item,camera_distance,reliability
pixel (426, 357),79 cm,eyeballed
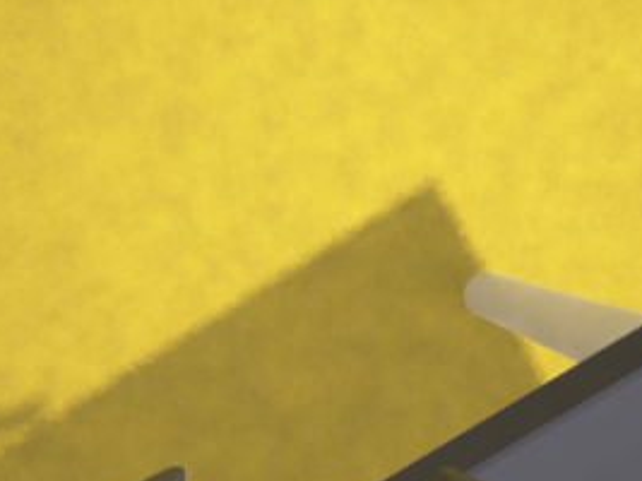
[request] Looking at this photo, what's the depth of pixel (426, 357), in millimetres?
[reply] 1100
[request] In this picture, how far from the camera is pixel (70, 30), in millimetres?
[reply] 990
